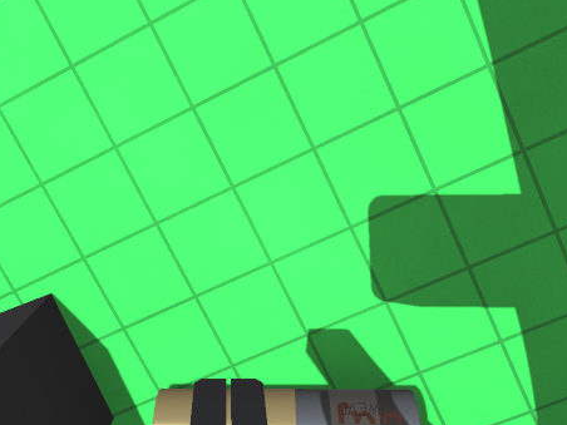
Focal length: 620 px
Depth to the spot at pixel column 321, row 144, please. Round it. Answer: 0.16 m
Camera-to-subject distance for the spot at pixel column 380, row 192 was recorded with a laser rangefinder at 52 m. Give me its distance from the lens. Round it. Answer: It looks closer to 0.17 m, so I'd double-check that 52 m.
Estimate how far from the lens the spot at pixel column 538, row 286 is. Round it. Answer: 0.17 m
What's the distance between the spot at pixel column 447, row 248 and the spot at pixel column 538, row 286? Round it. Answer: 0.03 m
